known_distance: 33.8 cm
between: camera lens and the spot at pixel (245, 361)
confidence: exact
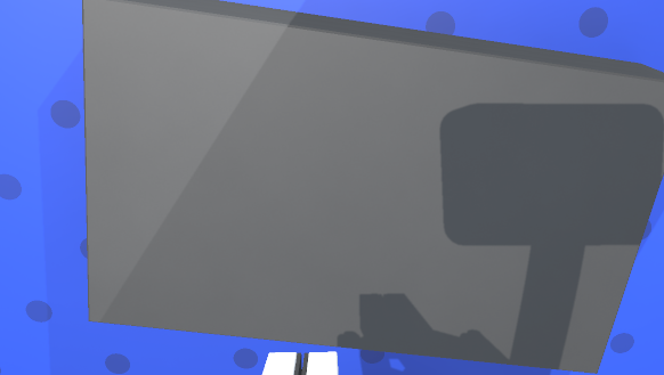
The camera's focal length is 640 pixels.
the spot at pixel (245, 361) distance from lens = 33.8 cm.
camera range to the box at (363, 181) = 24.9 cm.
